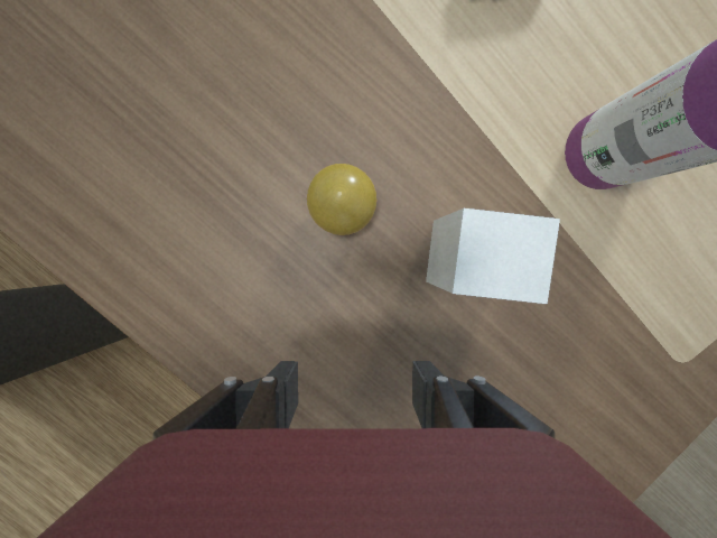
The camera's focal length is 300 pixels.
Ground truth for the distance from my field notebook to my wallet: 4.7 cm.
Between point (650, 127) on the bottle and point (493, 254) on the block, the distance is 9.7 cm.
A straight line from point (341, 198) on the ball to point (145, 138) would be 15 cm long.
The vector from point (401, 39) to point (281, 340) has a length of 22 cm.
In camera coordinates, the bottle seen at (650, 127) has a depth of 14.3 cm.
